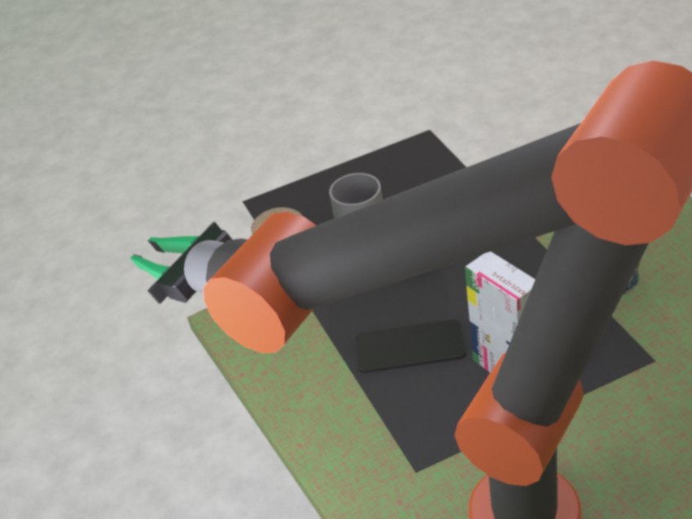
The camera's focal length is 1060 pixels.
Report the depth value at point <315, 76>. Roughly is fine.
Roughly 336 cm.
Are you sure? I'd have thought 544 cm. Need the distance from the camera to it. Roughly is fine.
336 cm, roughly.
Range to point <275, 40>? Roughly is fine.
Maybe 357 cm.
